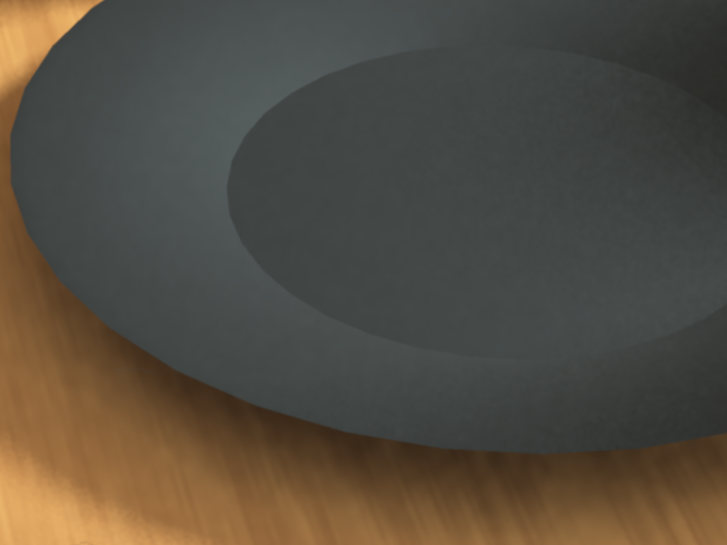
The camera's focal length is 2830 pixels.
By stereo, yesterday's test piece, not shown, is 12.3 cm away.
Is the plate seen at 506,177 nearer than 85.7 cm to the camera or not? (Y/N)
Y
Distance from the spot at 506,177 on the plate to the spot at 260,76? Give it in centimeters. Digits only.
5.8
